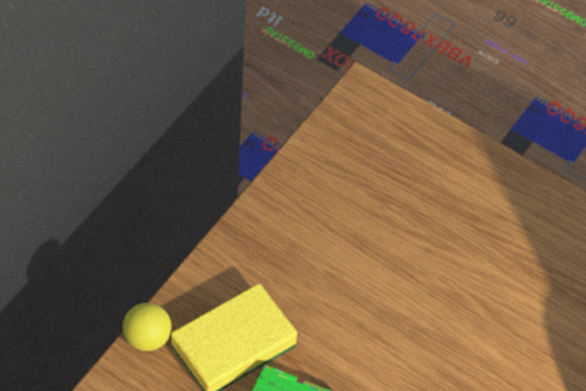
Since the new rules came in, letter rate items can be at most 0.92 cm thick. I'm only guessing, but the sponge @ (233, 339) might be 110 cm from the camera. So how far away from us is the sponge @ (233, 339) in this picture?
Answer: Seen from the camera, the sponge @ (233, 339) lies at a depth of 141 cm.
